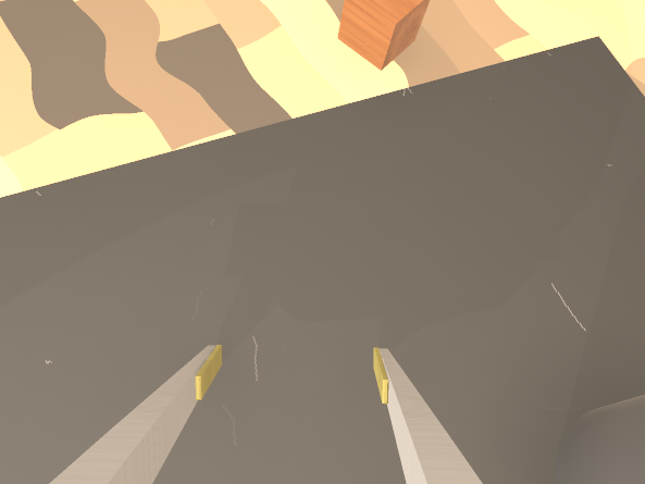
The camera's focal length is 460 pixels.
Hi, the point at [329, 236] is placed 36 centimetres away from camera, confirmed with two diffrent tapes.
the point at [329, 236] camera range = 36 centimetres
